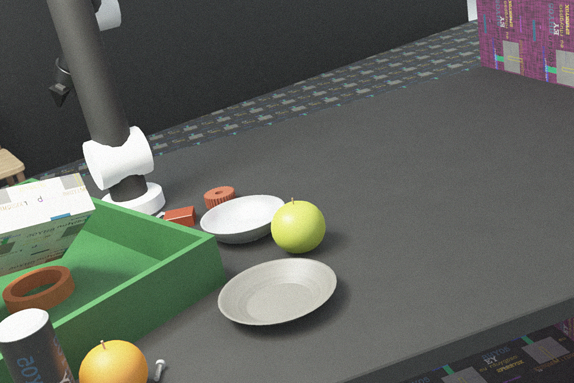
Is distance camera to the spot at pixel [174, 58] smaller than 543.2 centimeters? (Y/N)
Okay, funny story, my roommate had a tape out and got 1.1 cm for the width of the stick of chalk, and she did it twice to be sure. Y
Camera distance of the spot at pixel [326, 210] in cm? The depth of the spot at pixel [326, 210] is 105.6 centimeters.
